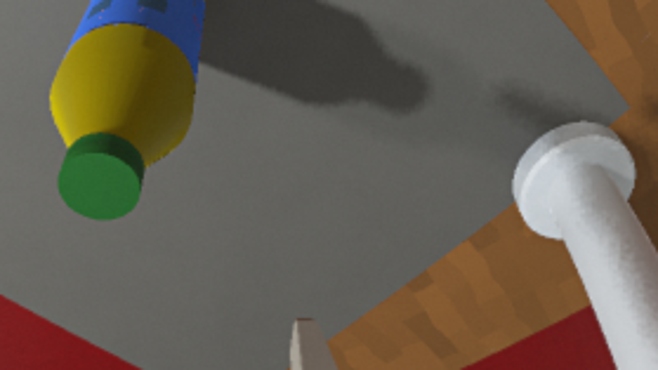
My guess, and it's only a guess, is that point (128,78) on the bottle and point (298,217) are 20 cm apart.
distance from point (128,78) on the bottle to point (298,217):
25 cm
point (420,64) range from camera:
42.8 cm
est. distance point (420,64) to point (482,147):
7.9 cm
